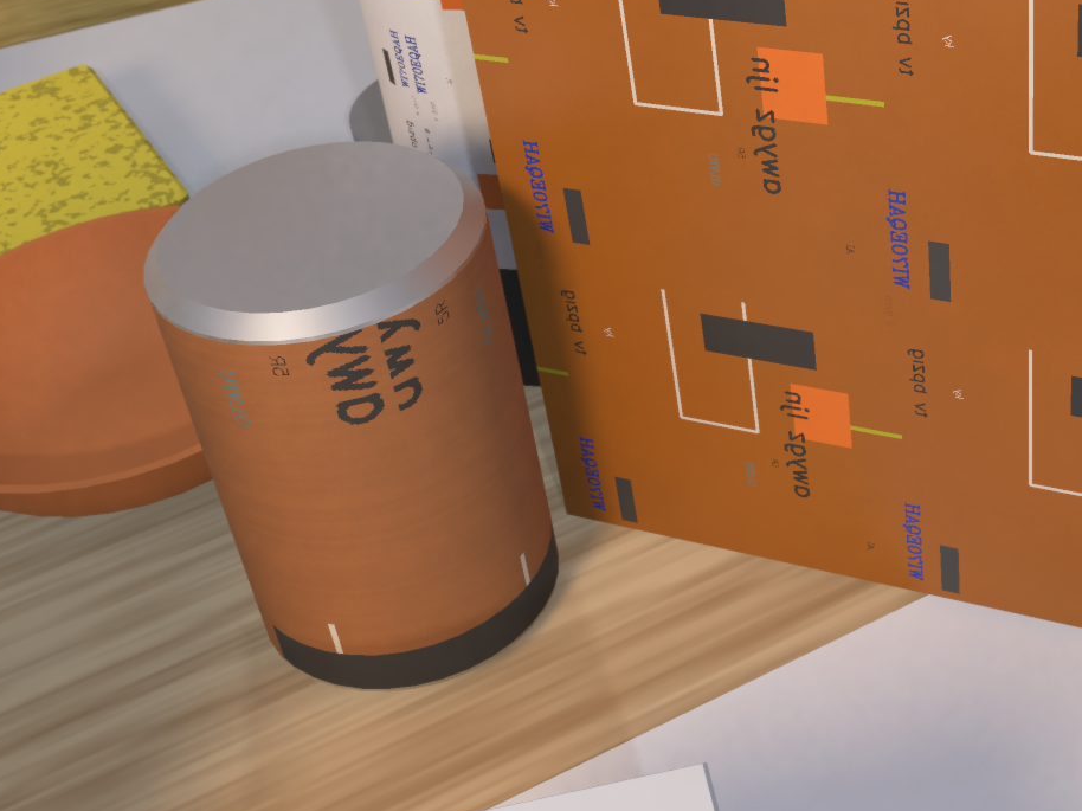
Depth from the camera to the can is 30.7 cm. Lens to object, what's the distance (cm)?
30.7
